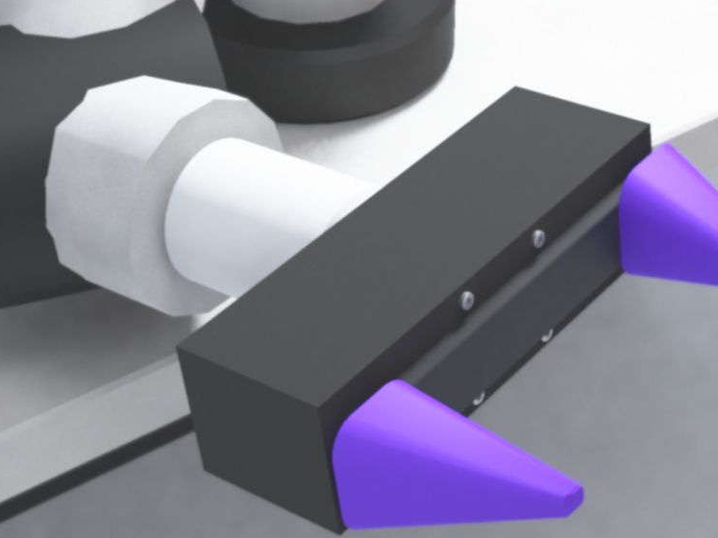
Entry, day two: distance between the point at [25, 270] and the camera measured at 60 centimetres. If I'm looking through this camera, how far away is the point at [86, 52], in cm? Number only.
59.7
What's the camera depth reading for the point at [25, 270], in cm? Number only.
60
